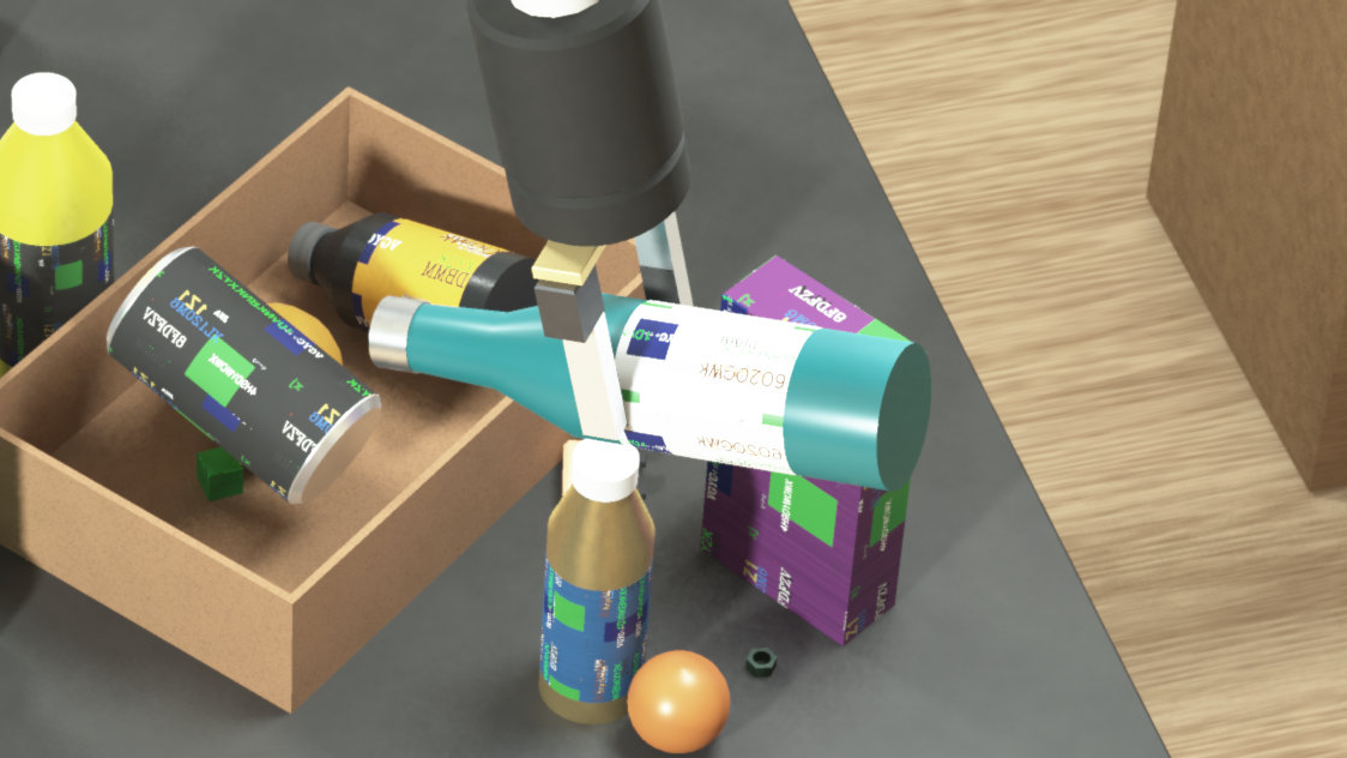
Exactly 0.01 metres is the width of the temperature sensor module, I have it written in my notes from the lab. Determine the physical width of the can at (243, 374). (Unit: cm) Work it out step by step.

Distance ≈ 259.8 cm
Opposite edges: (199, 427), (286, 321)
Apparent size = √((286 - 199)² + (427 - 321)²) = 137 px
Focal length ≈ 5510 px
Actual size = distance × apparent size / focal length = 259.8 × 137 / 5510 = 6.5 cm
